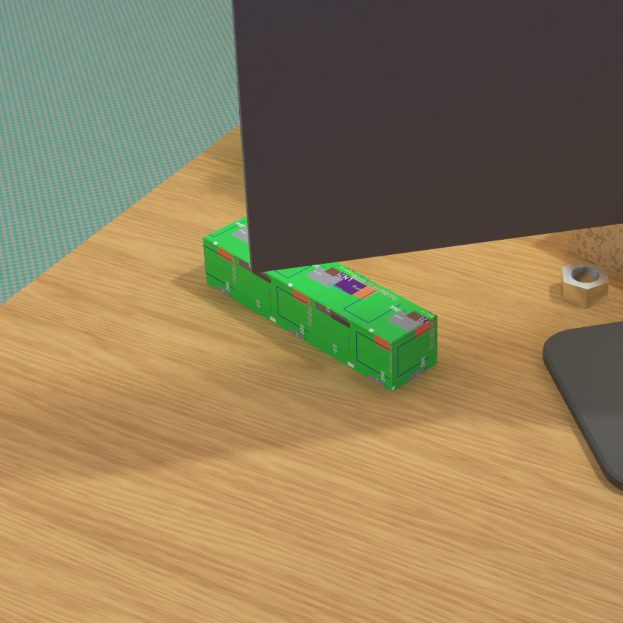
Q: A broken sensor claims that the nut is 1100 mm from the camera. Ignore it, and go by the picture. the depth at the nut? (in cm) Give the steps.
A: True size: about 3.3 cm
Edge pixels: (561, 284), (608, 284)
Apparent size = 608 - 561 = 47 px
Focal length: about 1560 px
Distance from the camera = focal length * true size / apparent size = 1560 * 3.3 / 47 = 109.5 cm
